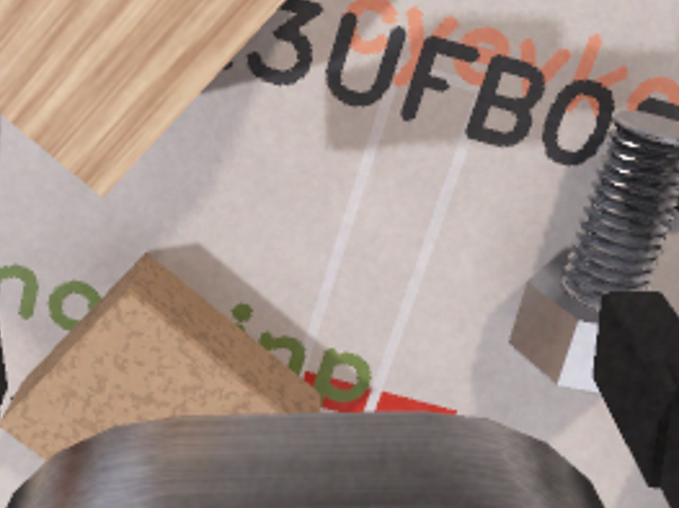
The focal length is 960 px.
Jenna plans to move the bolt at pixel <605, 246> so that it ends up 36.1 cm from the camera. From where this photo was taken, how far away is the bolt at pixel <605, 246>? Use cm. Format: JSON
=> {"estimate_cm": 22.3}
